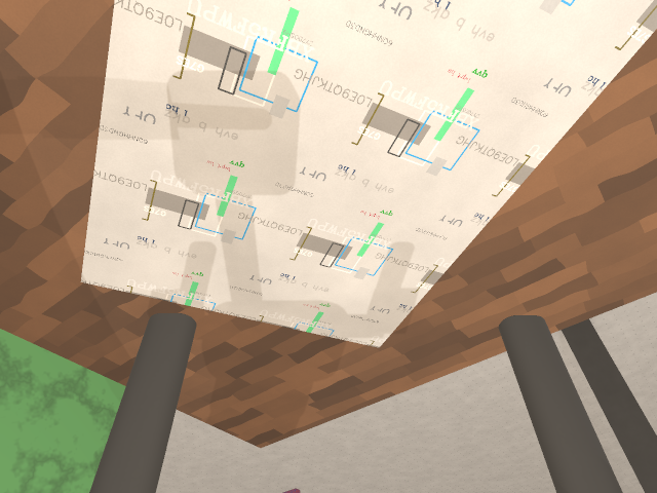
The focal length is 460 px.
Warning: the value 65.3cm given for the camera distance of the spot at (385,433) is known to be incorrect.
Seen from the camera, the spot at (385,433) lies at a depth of 220.5cm.
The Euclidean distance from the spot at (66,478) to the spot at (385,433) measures 187.8cm.
